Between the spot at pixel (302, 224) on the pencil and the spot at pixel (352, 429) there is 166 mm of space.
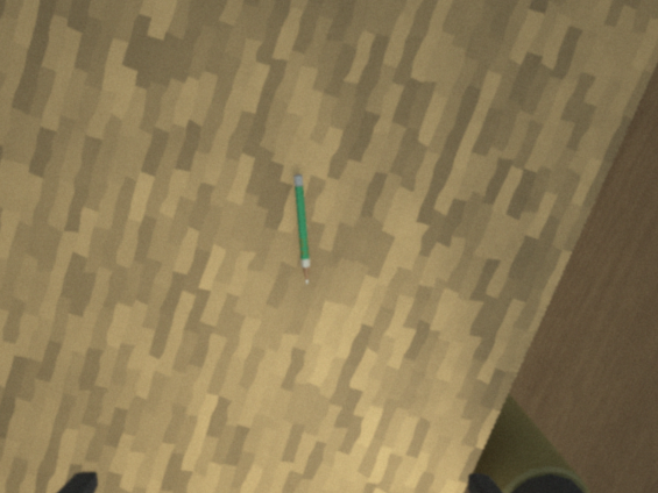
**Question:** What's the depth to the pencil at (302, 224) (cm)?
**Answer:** ~36.3 cm

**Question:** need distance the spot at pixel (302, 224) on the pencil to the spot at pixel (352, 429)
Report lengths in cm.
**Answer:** 16.6 cm

